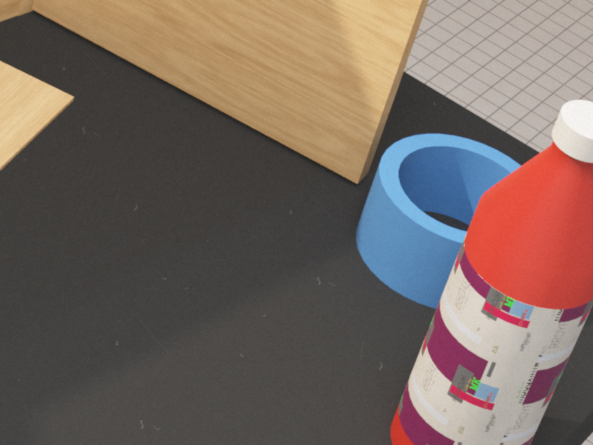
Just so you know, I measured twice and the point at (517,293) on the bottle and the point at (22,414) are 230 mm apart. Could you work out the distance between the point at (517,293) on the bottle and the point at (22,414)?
I'll go with the given 230 mm.
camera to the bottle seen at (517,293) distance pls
994 mm from the camera.
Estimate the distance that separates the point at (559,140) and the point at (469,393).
Straight line: 132 mm.
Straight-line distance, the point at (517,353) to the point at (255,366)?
Straight line: 147 mm.
